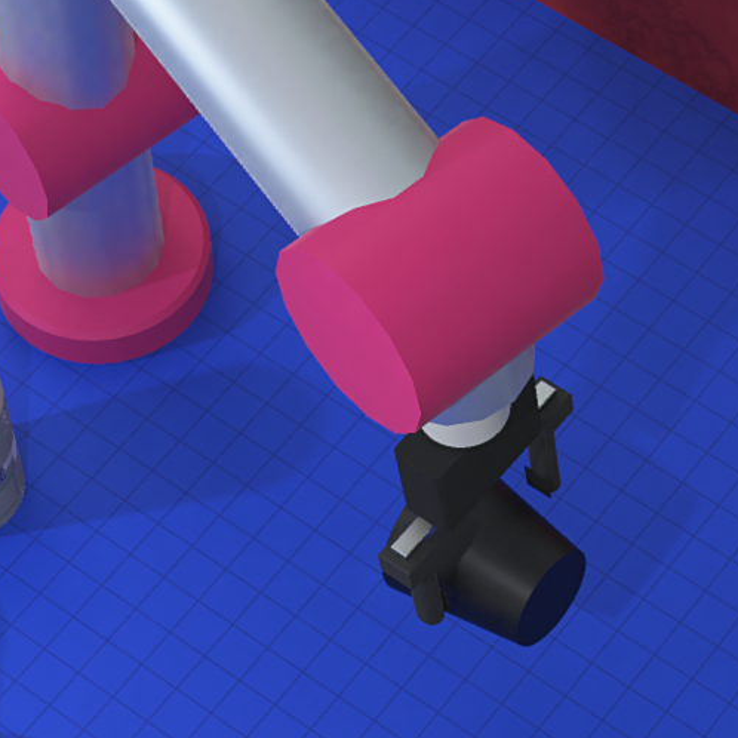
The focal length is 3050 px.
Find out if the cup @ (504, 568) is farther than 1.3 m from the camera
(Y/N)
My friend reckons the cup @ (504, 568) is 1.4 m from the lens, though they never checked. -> Y
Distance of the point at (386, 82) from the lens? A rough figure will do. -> 1.5 m
